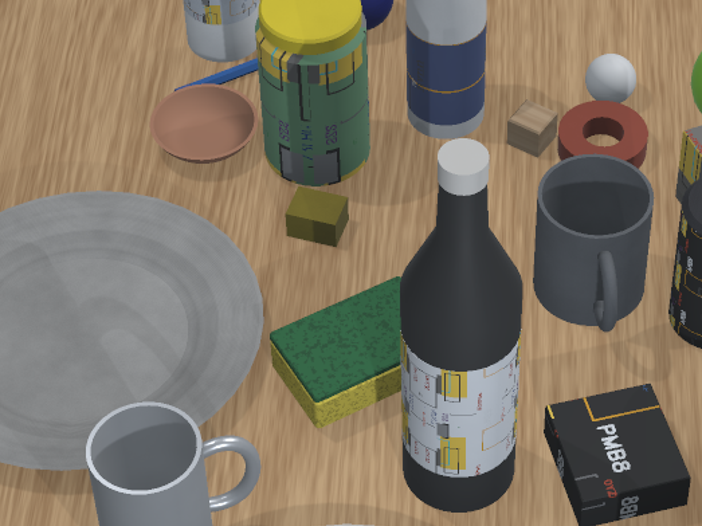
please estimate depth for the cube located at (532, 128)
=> I'd estimate 1.69 m.
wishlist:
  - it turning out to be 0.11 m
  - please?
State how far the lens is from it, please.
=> Depth: 1.69 m.
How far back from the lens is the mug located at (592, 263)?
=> I'd estimate 1.54 m.
